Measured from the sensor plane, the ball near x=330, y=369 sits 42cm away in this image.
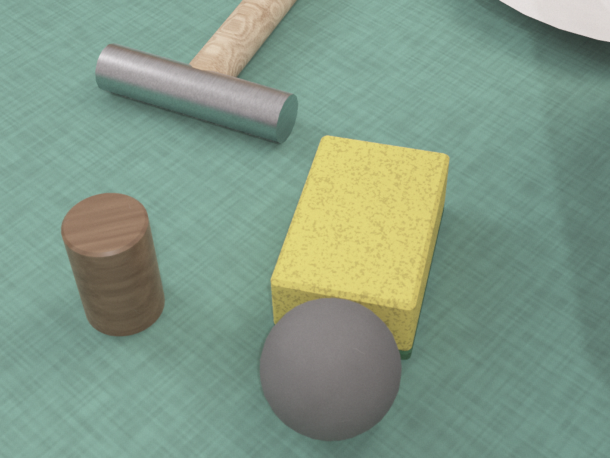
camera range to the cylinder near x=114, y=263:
46cm.
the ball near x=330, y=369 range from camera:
42cm.
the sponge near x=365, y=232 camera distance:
49cm.
